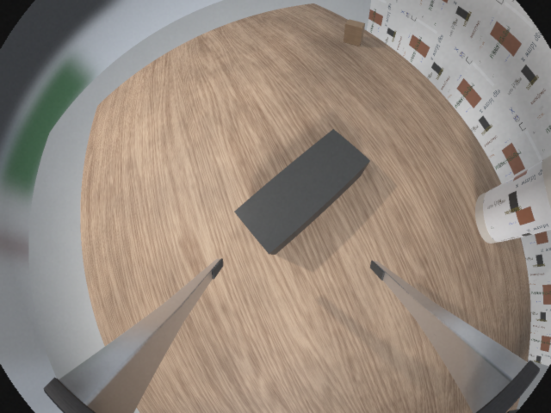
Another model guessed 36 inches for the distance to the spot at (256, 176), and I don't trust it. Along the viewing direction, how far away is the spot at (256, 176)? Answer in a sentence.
The spot at (256, 176) has a depth from the camera of 8 inches.

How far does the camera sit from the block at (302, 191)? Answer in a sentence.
The z-distance from the camera to the block at (302, 191) is 6 inches.

